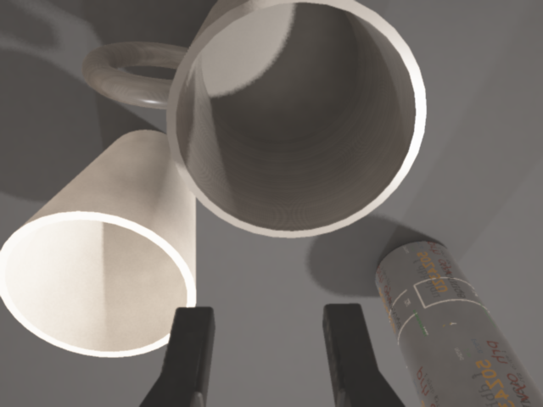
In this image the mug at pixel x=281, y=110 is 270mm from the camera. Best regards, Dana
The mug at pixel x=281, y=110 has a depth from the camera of 270mm.
